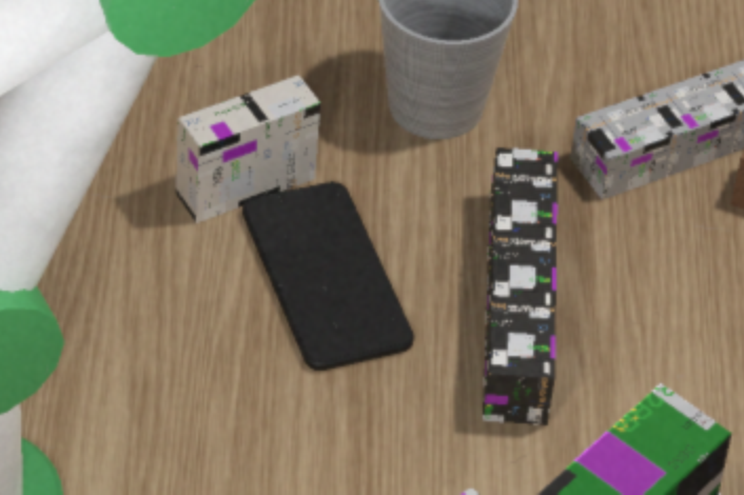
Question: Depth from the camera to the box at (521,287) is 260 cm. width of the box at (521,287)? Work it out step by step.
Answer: Distance from the camera = 260.0 cm (as stated)
Opposite edges: (487, 285), (554, 287)
Apparent span = √((554 - 487)² + (287 - 285)²) = 67 px
Focal length ≈ 3070 px
Physical span = distance from the camera · apparent span / focal length = 260.0 · 67 / 3070 = 5.7 cm
